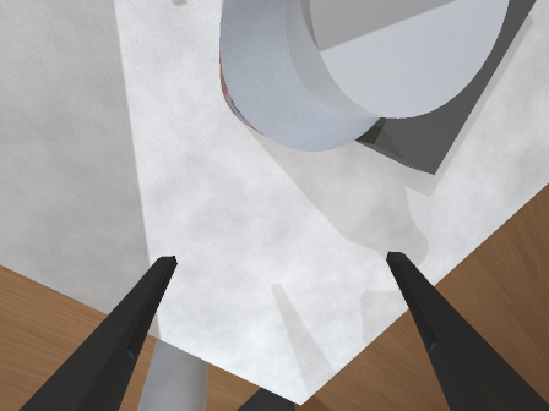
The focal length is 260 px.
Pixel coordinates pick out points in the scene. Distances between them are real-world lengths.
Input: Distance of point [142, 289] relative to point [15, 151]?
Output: Around 4.6 inches
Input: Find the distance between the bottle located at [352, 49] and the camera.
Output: Around 1.4 inches
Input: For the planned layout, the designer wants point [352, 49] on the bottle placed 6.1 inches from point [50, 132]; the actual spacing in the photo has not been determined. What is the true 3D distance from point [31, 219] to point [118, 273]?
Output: Around 2.1 inches
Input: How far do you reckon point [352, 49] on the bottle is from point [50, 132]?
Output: Around 6.3 inches
